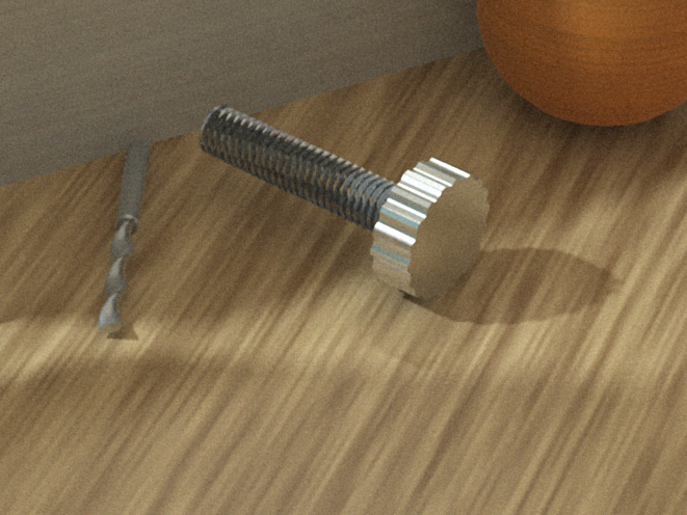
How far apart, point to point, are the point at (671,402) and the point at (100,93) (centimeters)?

about 20.1 cm

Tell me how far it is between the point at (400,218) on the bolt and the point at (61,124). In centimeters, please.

about 12 cm

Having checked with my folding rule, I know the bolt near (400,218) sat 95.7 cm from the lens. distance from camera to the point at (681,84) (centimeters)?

about 102.8 cm

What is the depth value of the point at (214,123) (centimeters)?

about 100.5 cm

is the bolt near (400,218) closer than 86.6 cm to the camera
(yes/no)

no

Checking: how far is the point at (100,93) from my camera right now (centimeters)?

about 101.8 cm

